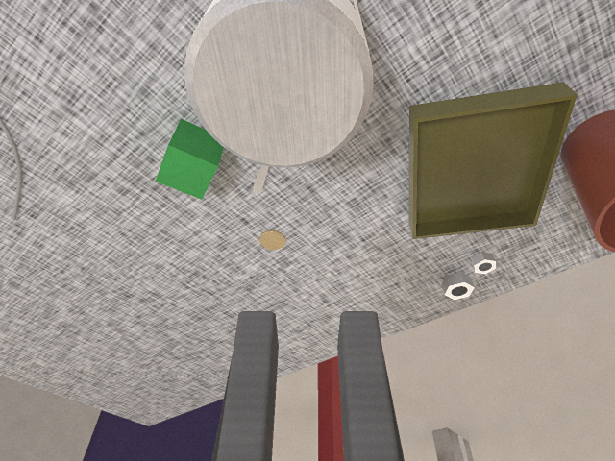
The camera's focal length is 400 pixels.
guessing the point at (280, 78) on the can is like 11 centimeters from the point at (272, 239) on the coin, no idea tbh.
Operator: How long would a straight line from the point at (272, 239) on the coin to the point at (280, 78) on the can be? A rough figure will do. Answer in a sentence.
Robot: The point at (272, 239) on the coin and the point at (280, 78) on the can are 23 centimeters apart.
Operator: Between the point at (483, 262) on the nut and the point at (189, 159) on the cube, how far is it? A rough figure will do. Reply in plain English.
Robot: Straight-line distance, the point at (189, 159) on the cube to the point at (483, 262) on the nut: 28 centimeters.
